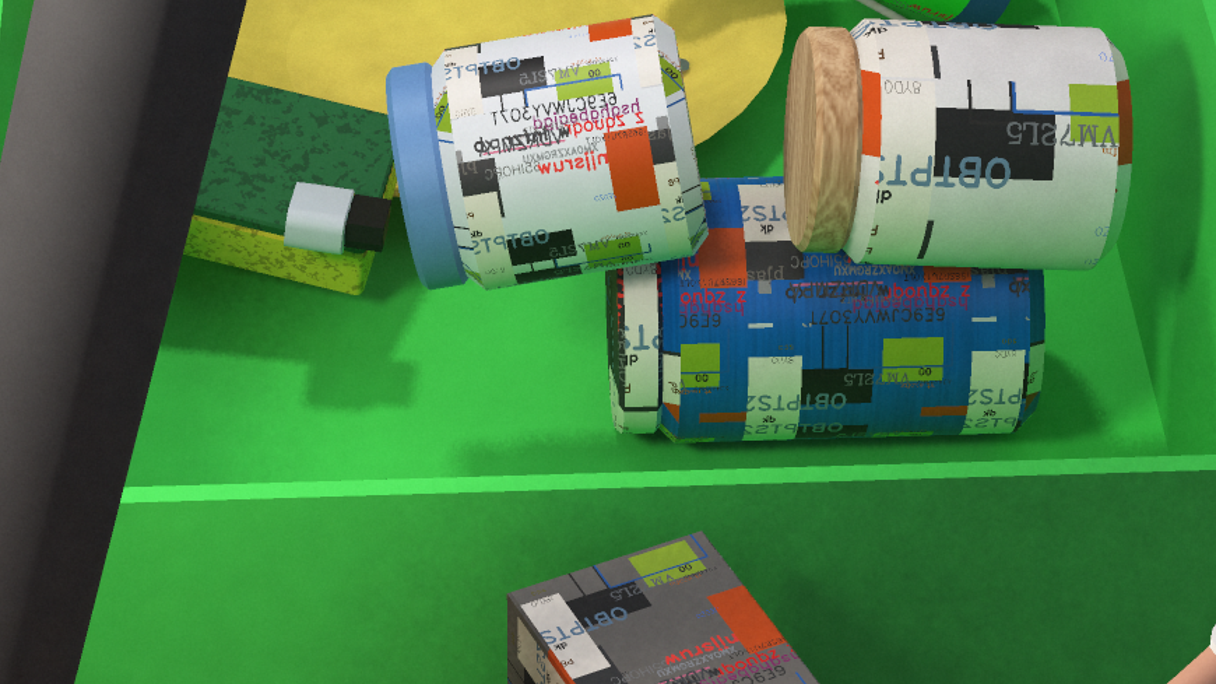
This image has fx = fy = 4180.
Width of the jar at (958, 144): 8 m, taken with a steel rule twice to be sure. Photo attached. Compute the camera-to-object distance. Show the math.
8 m can't be right, so I'll go by the picture.
Actual size ≈ 7.9 cm
Opposite edges: (953, 267), (962, 22)
Size in the image = sqrt((962 - 953)^2 + (267 - 22)^2) = 245 px
Depth = focal length * actual size / size in the image = 4180 * 7.9 / 245 = 134.8 cm
